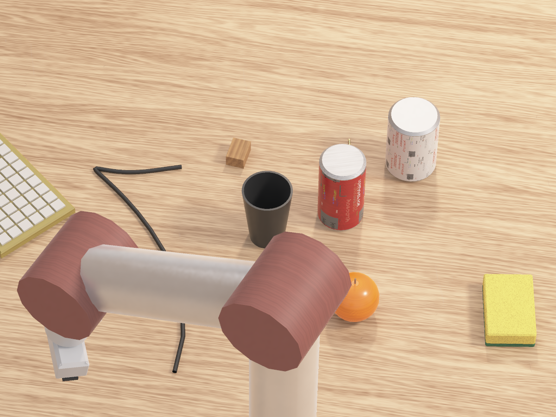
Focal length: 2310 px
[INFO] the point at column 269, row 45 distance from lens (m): 3.5
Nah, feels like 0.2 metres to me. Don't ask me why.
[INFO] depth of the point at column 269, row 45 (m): 3.5
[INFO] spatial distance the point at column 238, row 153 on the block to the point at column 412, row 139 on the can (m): 0.3
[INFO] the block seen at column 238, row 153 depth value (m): 3.4
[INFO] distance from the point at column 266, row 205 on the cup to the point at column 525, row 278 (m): 0.4
